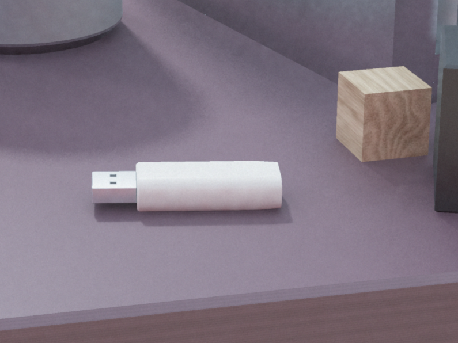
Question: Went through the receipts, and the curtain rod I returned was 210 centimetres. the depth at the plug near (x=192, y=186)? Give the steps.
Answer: Physical span ≈ 5.0 cm
Opposite edges: (91, 187), (281, 185)
Span in the image = √((281 - 91)² + (187 - 185)²) = 190 px
Focal length ≈ 1650 px
Depth = focal length · physical span / span in the image = 1650 · 5.0 / 190 = 43.4 cm
